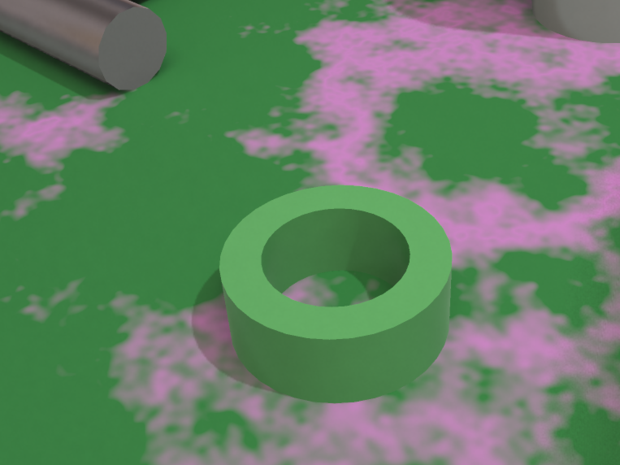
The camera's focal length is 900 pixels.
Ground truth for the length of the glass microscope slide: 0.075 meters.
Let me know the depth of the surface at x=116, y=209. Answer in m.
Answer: About 0.243 meters from the camera.
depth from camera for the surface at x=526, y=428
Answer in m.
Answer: Approximately 0.178 meters.
